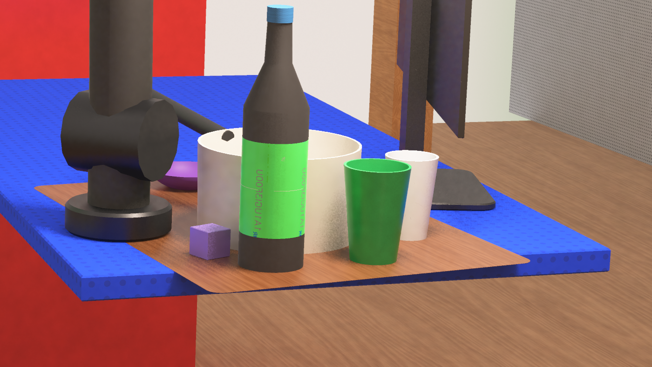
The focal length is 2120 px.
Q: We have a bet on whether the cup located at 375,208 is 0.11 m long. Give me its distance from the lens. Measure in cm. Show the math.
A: Real size ≈ 13.1 cm
Edges: (377, 158), (377, 265)
Size in the image = 265 - 158 = 107 px
Distance = focal length · real size / size in the image = 2120 · 13.1 / 107 = 259.6 cm
